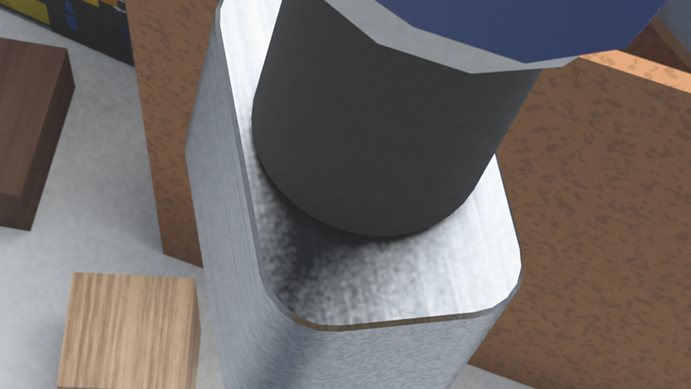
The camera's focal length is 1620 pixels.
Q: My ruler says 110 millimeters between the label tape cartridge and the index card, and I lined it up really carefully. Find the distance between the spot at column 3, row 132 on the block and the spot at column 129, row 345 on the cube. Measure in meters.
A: 0.116 m.
